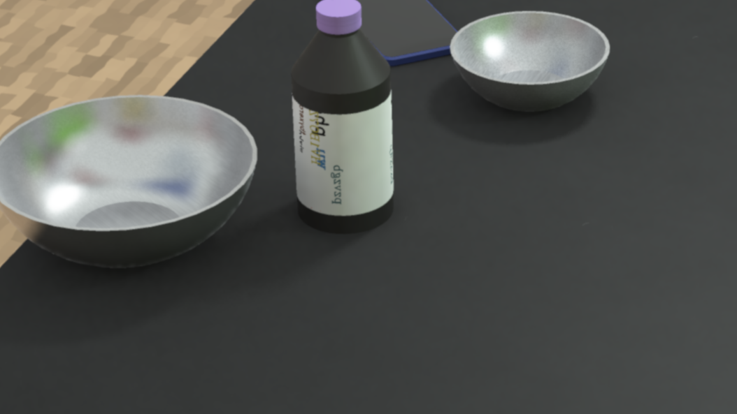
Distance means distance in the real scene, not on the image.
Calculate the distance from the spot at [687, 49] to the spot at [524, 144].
About 20 centimetres apart.
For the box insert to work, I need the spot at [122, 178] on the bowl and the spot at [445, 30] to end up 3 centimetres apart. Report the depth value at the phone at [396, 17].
Maybe 192 centimetres.
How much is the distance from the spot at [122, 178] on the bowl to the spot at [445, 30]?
About 33 centimetres apart.
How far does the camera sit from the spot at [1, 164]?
Close to 165 centimetres.
